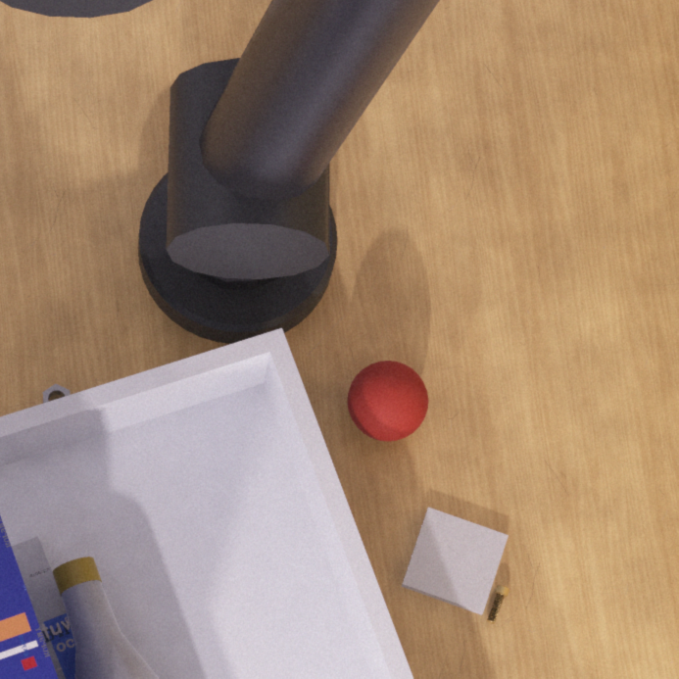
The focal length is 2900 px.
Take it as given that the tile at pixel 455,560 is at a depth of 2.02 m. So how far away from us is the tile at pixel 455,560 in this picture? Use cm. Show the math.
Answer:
Depth ≈ 202.0 cm (as stated)
There's nothing to calculate: the depth is 202.0 cm.
